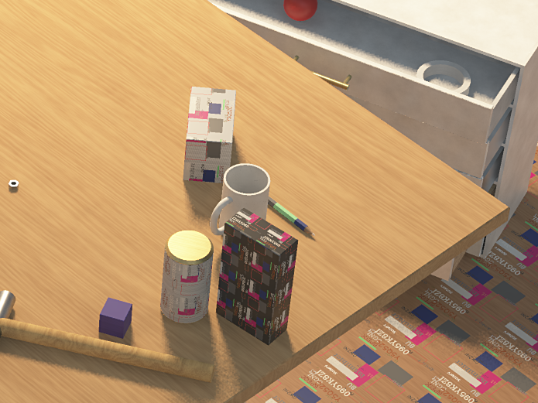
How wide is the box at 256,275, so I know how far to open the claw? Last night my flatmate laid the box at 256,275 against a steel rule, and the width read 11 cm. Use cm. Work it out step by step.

Physical size ≈ 11.0 cm (your figure)
There's nothing to calculate: the width is 11.0 cm.
